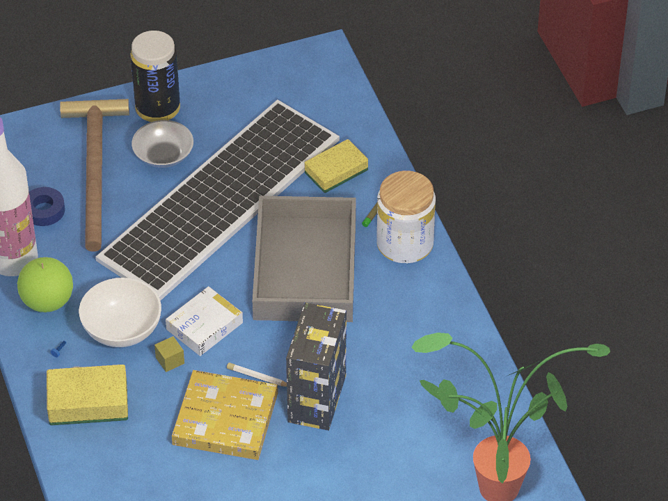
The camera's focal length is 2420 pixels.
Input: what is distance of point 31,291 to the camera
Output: 3.61 meters
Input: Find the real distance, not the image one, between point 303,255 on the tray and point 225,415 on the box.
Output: 0.34 meters
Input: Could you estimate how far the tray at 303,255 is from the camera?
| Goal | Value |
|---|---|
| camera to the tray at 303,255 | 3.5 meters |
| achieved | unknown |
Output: 3.73 meters
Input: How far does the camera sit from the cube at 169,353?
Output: 3.57 meters
